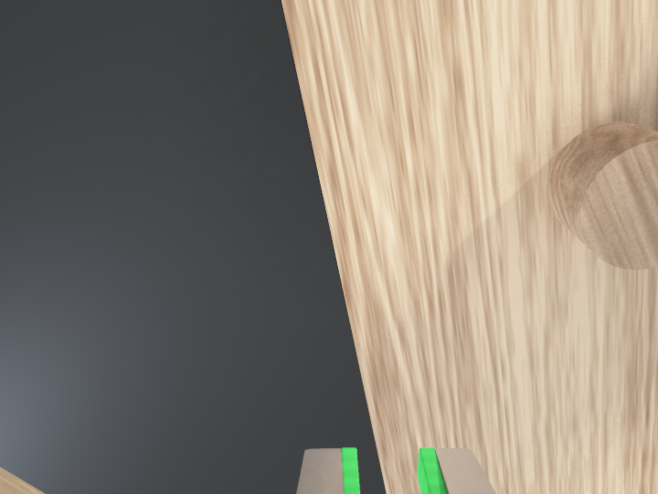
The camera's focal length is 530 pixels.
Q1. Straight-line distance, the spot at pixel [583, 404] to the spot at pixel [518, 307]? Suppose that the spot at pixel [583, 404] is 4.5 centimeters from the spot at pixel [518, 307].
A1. 4.5 centimeters

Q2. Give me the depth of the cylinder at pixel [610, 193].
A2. The camera is 12.3 centimeters from the cylinder at pixel [610, 193].

